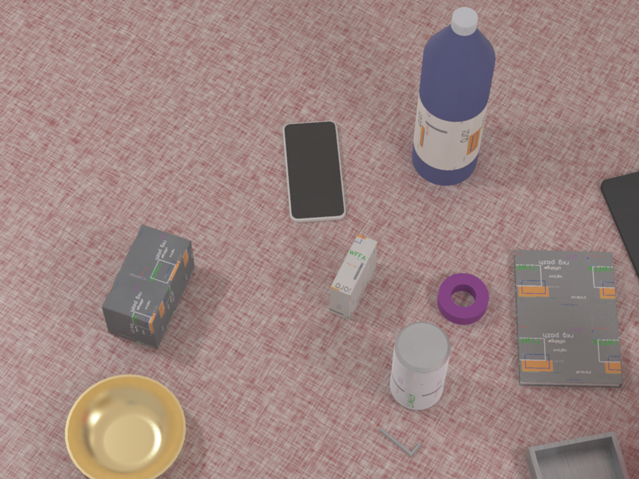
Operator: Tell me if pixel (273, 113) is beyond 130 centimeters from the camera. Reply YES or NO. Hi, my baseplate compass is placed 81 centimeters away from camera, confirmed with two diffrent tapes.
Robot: YES
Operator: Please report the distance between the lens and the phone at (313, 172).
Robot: 204 centimeters
